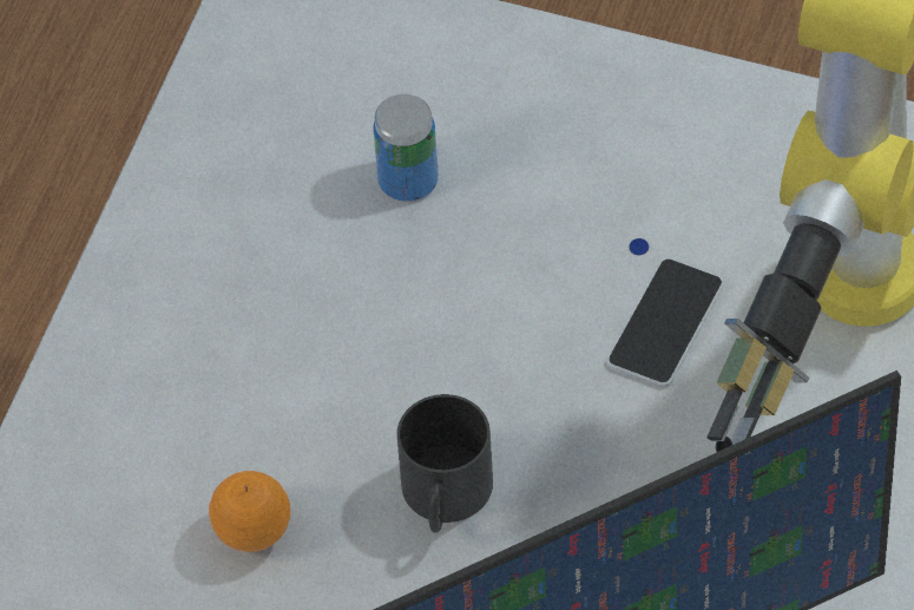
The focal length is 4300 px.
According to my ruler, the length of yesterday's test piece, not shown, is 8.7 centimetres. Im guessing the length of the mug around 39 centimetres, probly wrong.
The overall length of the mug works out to 13 centimetres.
